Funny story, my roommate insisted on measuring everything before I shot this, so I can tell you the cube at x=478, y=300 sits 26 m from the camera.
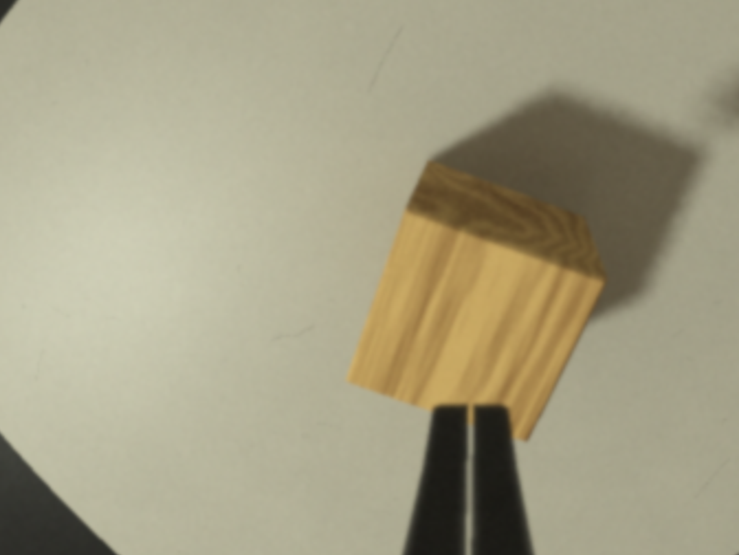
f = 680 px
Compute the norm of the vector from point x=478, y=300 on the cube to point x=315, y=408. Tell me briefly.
I get 0.087 m.
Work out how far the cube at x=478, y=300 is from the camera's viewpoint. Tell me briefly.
That 26 m doesn't fit this picture. I'd estimate 0.134 m.
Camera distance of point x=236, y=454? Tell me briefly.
Its depth is about 0.217 m.
